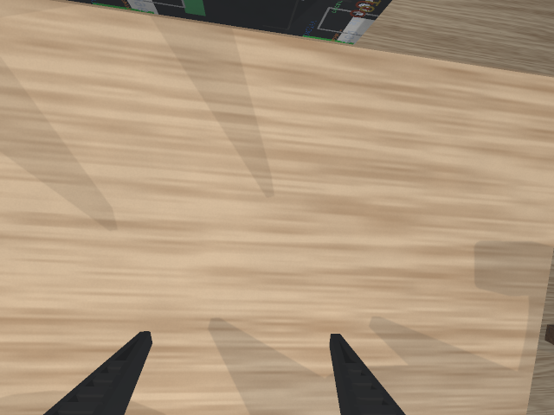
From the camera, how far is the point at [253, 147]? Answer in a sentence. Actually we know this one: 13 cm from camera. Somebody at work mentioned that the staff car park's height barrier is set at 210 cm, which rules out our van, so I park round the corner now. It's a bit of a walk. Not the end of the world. You said it's 13 cm.
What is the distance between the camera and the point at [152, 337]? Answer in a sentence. The camera is 13 cm from the point at [152, 337].
